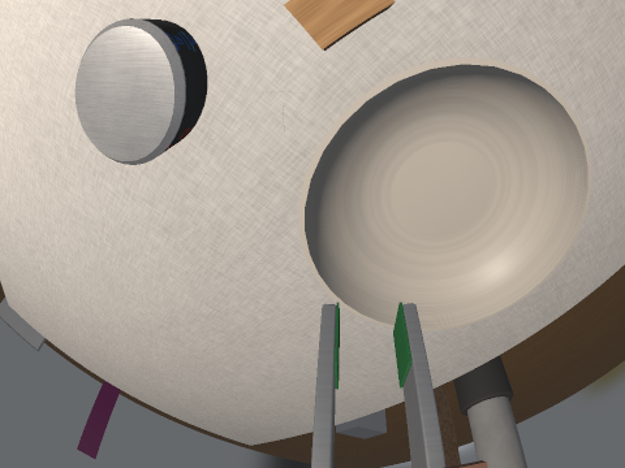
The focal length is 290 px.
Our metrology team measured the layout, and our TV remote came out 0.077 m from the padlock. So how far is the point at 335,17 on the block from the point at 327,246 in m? 0.123 meters.
